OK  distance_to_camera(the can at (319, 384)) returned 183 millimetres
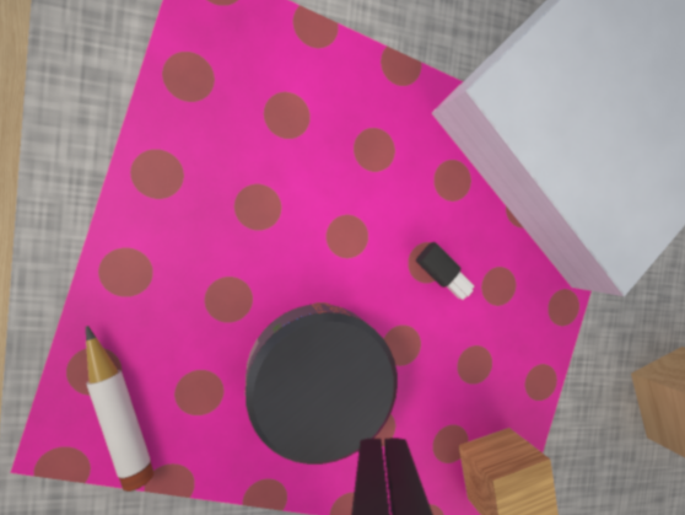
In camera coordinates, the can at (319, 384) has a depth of 183 millimetres.
